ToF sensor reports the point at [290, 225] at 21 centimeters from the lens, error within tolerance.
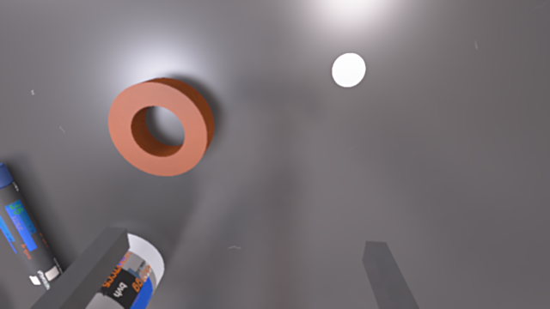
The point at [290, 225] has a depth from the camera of 21 centimeters.
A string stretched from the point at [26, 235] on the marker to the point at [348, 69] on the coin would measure 25.1 centimeters.
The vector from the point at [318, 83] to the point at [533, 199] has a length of 17.2 centimeters.
